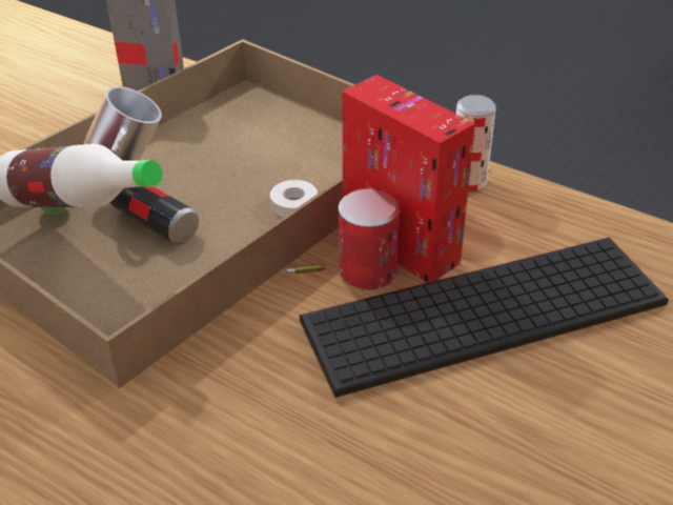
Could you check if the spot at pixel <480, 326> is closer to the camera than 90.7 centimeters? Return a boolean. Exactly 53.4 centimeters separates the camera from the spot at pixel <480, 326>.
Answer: True.
